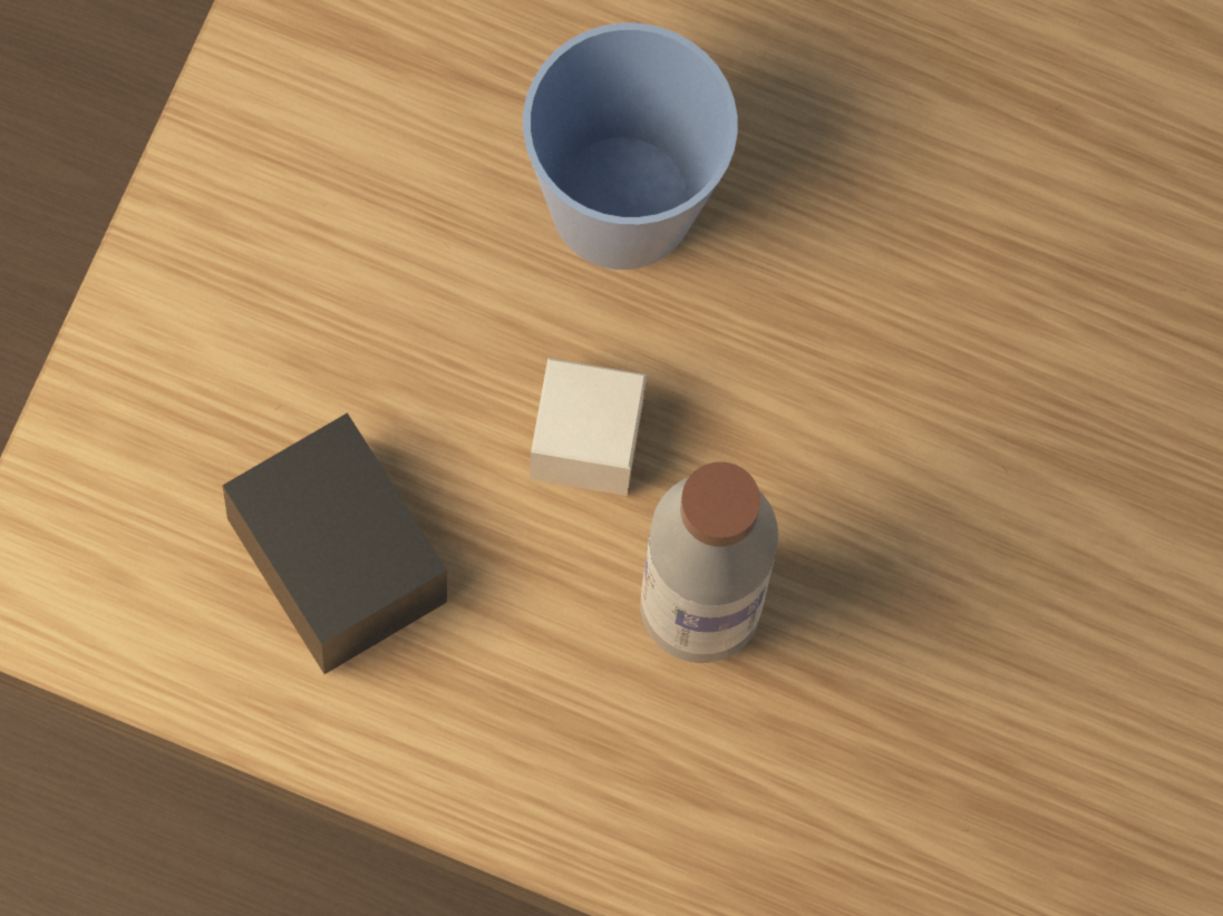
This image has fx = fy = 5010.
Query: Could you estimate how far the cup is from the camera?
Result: The camera is 2.1 m from the cup.
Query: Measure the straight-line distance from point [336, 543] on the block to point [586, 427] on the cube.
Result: Looks like 0.11 m.
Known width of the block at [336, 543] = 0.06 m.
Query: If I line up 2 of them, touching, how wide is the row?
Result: That comes to 0.12 m.
